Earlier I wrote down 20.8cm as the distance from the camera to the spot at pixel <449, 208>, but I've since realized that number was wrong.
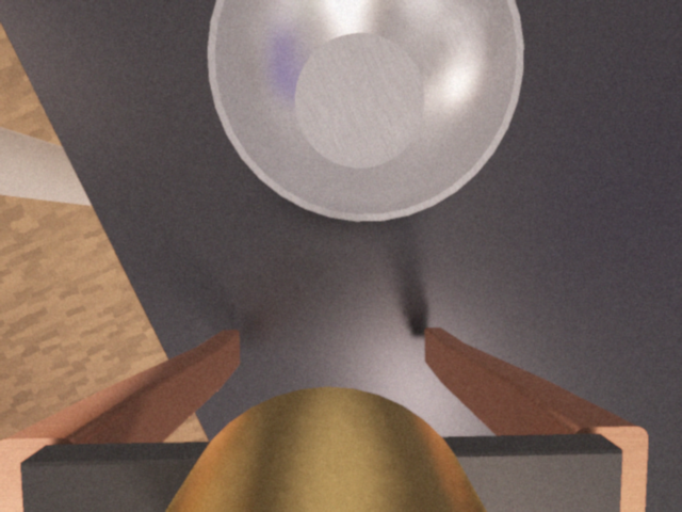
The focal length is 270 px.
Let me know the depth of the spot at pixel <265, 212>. 15.8cm.
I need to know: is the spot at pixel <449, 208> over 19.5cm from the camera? No.
